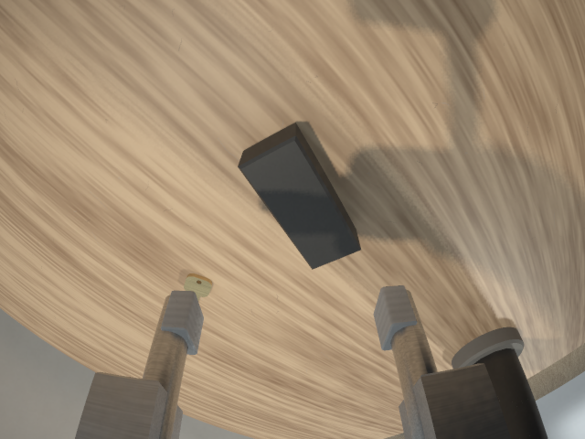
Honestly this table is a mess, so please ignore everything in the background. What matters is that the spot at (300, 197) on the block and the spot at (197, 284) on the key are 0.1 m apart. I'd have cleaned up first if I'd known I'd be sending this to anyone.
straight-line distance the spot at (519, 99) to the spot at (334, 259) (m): 0.13
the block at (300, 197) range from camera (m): 0.14
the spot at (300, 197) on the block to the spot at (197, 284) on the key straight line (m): 0.1
